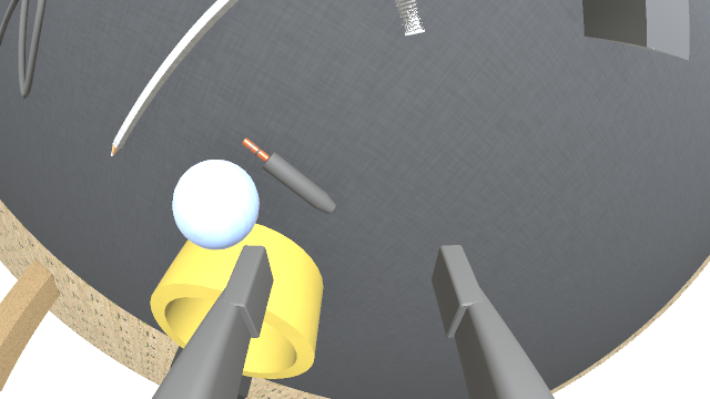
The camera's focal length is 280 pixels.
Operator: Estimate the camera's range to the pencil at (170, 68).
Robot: 3.8 inches
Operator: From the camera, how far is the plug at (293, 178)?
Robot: 4.8 inches
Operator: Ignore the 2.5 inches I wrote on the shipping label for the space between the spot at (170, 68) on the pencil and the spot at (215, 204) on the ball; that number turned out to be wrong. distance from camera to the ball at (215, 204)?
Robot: 3.8 inches
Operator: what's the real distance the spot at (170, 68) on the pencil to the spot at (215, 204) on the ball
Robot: 2.6 inches
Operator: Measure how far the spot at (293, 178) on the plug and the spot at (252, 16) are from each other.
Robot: 2.8 inches
